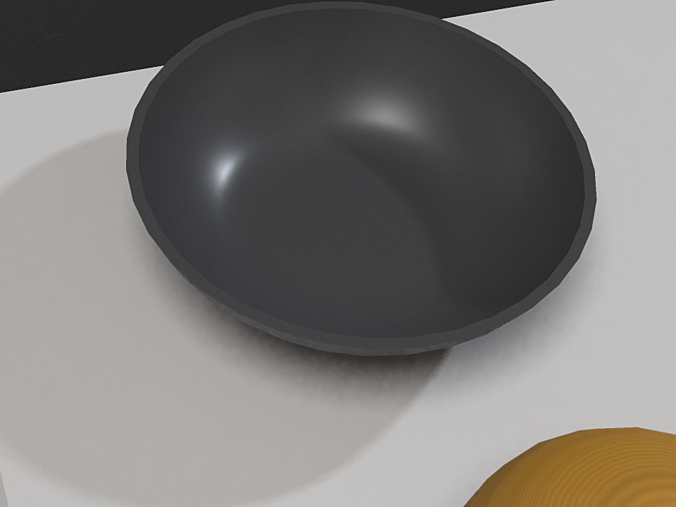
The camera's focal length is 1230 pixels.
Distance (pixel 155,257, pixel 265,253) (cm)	2.9
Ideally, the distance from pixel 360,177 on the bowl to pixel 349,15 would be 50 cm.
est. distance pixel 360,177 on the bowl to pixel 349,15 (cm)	4.6
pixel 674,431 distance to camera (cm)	30.5
